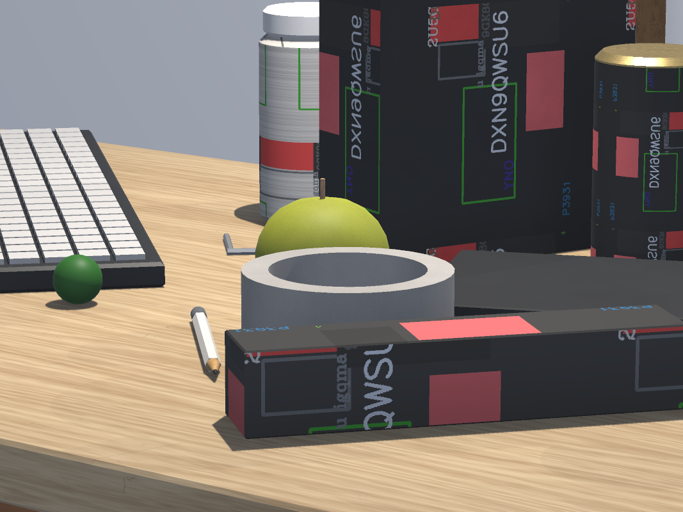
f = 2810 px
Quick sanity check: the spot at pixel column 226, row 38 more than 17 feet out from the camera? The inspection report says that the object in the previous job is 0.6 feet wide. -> nope
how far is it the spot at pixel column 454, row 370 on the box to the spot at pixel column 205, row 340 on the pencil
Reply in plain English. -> Roughly 0.6 feet.
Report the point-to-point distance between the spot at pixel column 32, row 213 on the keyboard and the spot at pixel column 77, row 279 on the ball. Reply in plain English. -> The distance is about 0.6 feet.
